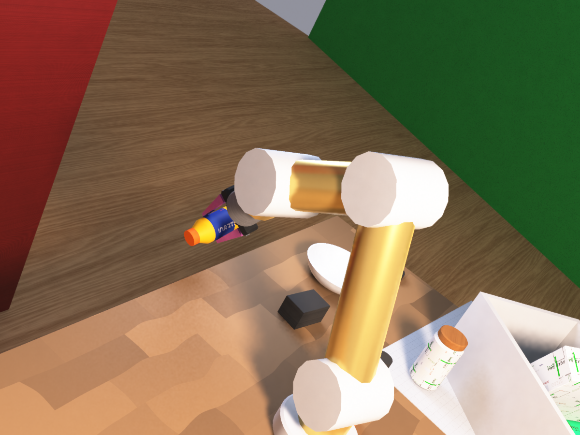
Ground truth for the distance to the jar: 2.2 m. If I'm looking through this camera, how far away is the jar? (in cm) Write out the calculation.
Distance from the camera ≈ 220.0 cm, as given
No estimate is needed, so the answer is 220.0 cm.
